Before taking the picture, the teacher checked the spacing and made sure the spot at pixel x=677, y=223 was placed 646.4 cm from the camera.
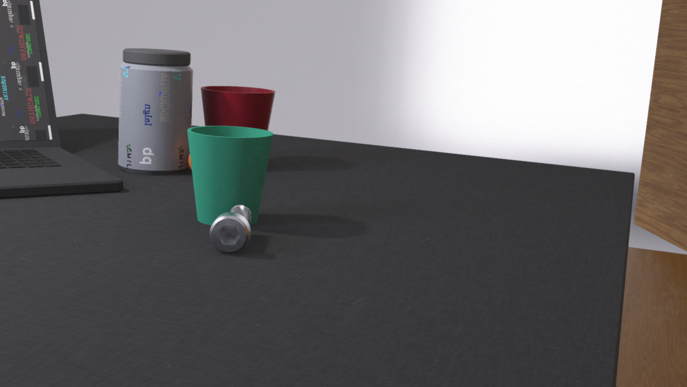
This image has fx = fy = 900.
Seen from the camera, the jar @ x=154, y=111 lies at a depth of 128.7 cm.
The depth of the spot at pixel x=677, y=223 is 646.4 cm.
